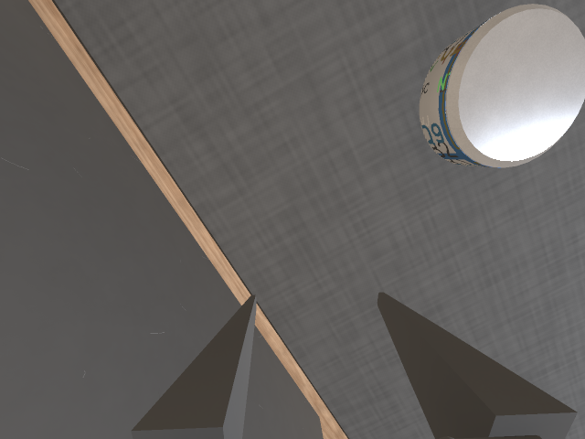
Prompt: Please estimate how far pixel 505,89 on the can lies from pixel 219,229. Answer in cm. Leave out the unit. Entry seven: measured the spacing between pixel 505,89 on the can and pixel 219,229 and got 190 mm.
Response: 19

